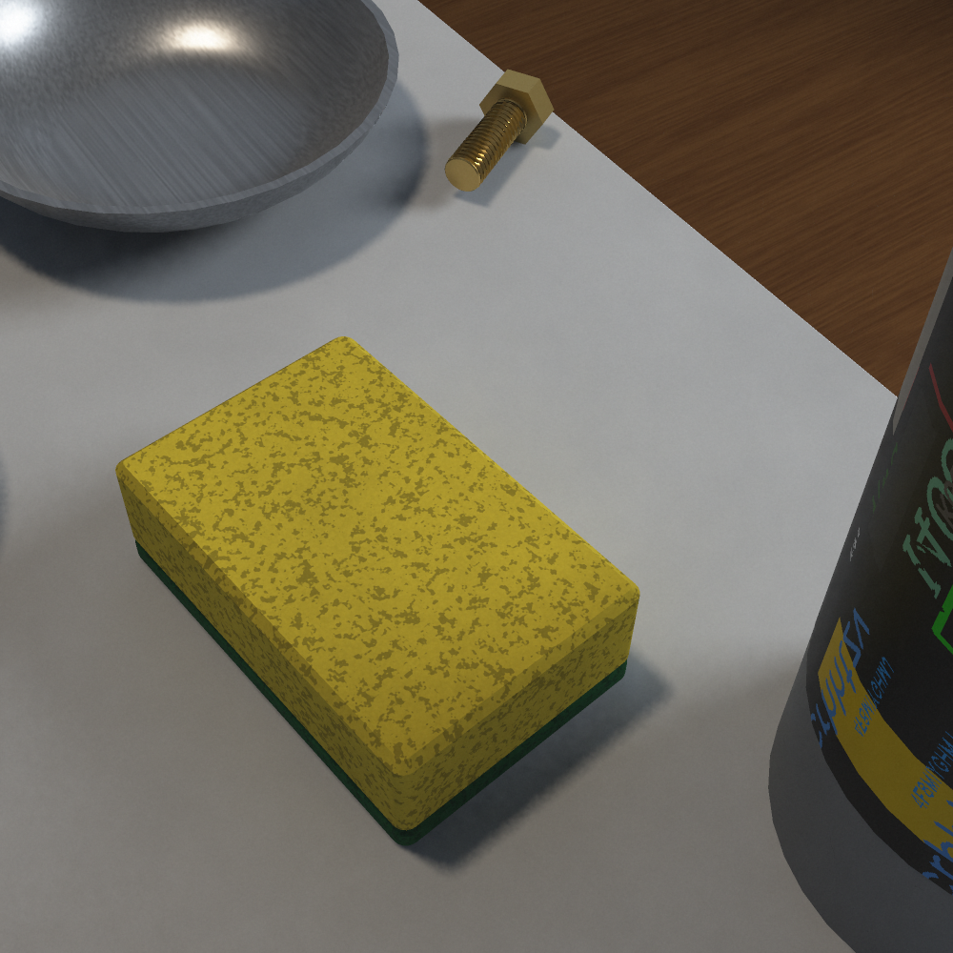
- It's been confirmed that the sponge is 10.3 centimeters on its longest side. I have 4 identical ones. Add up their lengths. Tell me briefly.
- That would be 41.2 centimeters.
